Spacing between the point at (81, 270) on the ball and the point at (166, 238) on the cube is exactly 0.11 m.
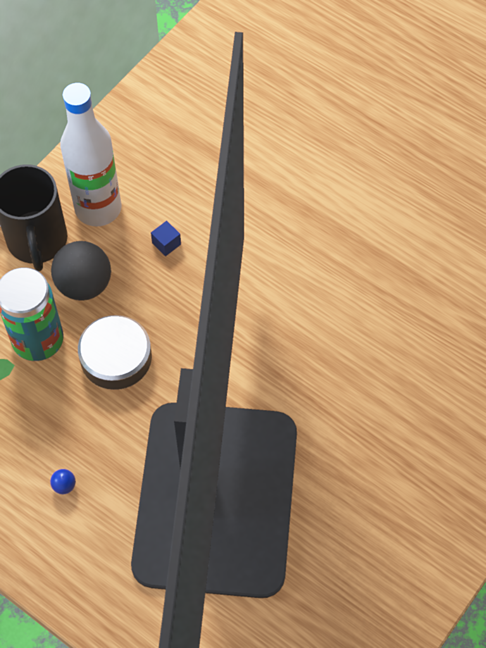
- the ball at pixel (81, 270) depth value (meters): 1.35
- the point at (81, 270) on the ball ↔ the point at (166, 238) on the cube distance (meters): 0.11
